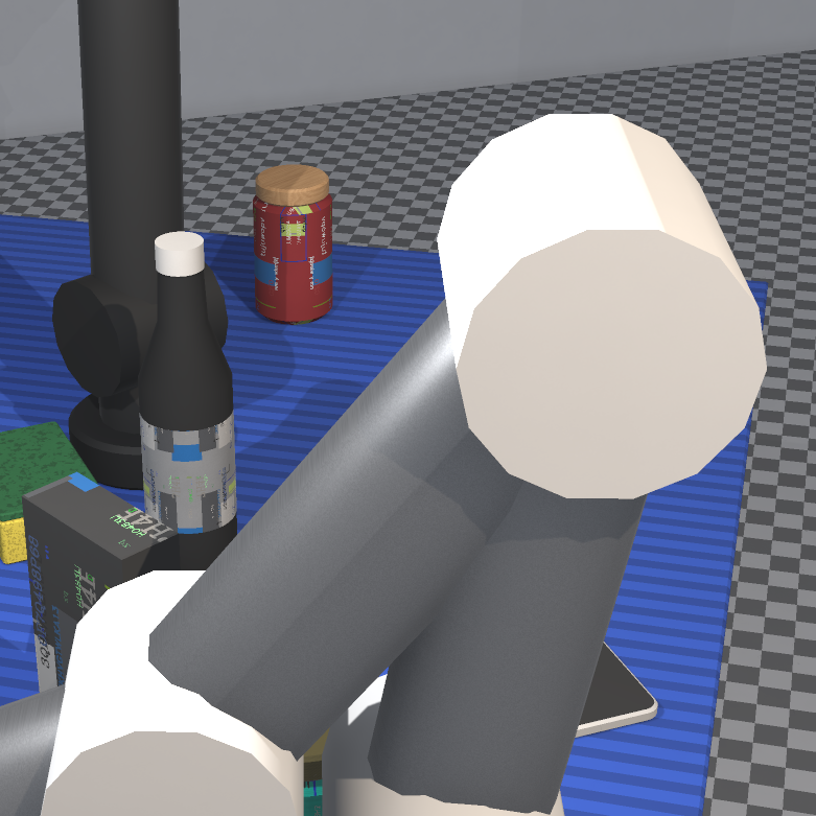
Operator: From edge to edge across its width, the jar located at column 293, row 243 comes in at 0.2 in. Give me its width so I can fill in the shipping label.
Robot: Roughly 0.2 feet. The 0.2 in figure must have the wrong number or unit.
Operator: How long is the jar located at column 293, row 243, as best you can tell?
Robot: 0.4 feet
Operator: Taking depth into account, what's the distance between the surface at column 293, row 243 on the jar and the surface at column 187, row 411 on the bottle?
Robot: 1.3 feet
